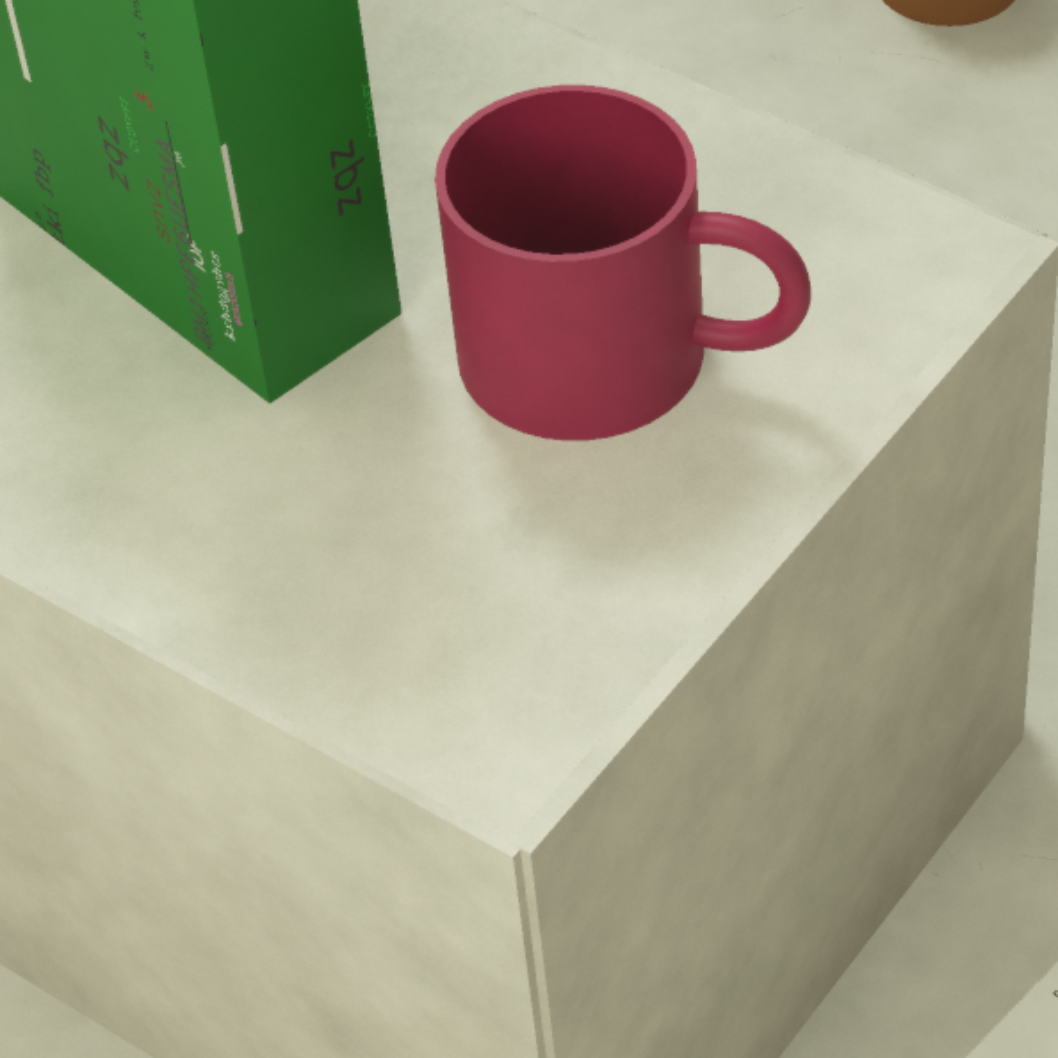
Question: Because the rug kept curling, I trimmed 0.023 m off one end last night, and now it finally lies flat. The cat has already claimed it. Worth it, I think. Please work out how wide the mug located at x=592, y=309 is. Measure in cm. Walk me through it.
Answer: Depth ≈ 97.8 cm
Edges: (455, 334), (697, 184)
Size in the image = √((697 − 455)² + (334 − 184)²) = 285 px
Focal length ≈ 3210 px
Physical size = depth × size in the image ÷ focal length = 97.8 × 285 ÷ 3210 = 8.7 cm
